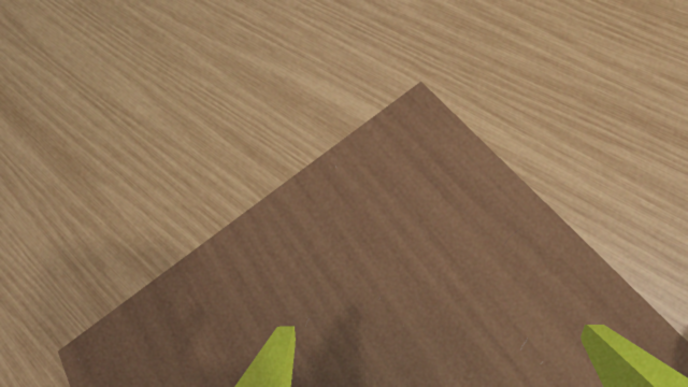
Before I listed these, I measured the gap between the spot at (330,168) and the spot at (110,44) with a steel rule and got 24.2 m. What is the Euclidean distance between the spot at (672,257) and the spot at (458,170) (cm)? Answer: 12.4 centimetres
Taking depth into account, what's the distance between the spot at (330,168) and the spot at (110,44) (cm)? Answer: Roughly 24.2 centimetres. The 24.2 m figure must have the wrong number or unit.
